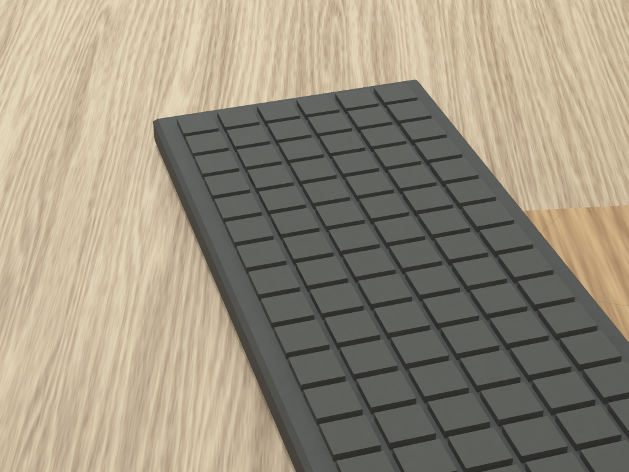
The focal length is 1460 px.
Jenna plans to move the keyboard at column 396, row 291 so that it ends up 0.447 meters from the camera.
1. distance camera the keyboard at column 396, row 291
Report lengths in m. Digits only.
0.545
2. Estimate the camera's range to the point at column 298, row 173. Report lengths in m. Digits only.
0.621
